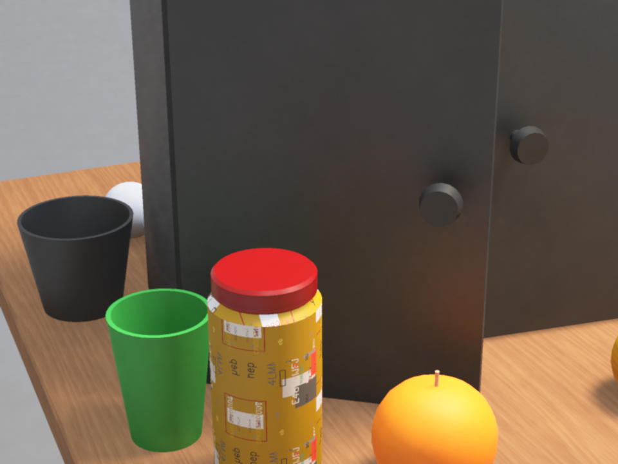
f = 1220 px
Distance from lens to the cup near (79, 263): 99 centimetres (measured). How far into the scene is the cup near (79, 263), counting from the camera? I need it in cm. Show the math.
Distance ≈ 99.0 cm (as stated)
No estimate is needed, so the answer is 99.0 cm.
